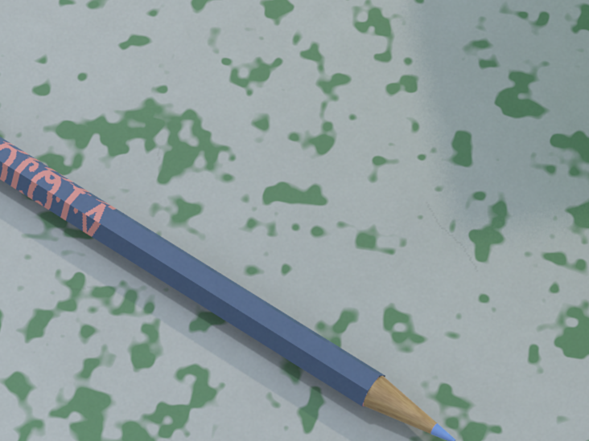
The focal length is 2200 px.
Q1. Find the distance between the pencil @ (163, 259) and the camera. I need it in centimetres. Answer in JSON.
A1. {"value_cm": 42.8}

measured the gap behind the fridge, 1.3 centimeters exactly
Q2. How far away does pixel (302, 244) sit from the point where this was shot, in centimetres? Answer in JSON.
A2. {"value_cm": 43.8}

